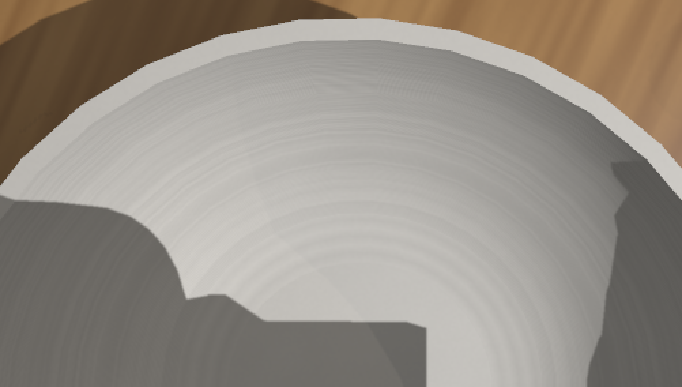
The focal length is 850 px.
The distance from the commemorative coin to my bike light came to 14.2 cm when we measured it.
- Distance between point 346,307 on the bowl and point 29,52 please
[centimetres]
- approx 7.9 cm
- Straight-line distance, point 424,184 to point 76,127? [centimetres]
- 6.2 cm
